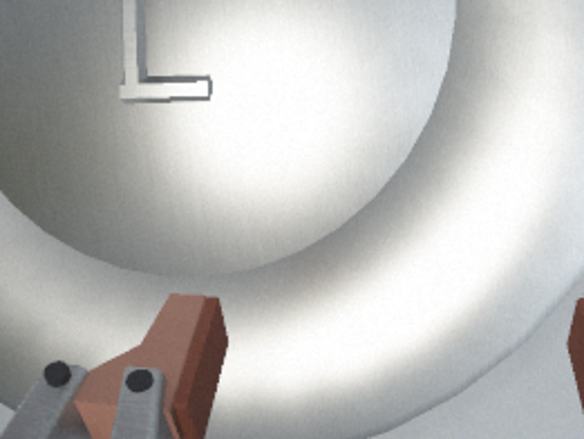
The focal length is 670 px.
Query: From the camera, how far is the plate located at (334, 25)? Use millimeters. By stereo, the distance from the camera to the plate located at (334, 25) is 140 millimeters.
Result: 140 millimeters
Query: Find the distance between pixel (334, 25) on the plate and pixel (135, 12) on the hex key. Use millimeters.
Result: 44 millimeters
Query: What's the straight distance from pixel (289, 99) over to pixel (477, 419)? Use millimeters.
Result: 95 millimeters
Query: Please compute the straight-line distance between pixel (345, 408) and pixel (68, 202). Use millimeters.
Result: 82 millimeters
